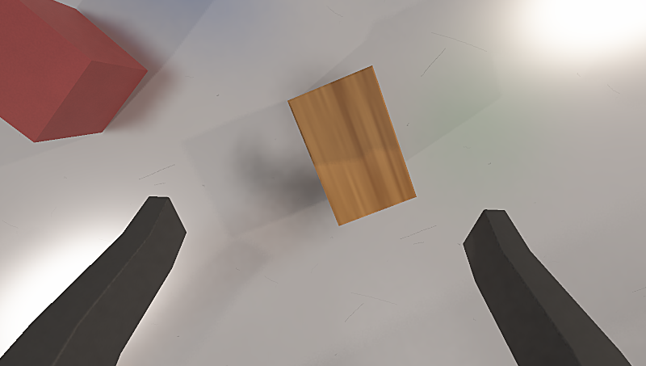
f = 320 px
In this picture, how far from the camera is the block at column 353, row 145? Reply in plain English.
Looks like 0.136 metres.
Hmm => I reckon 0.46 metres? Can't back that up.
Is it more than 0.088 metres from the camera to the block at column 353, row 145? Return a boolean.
true
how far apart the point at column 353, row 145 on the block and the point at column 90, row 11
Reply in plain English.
That's roughly 0.16 metres.
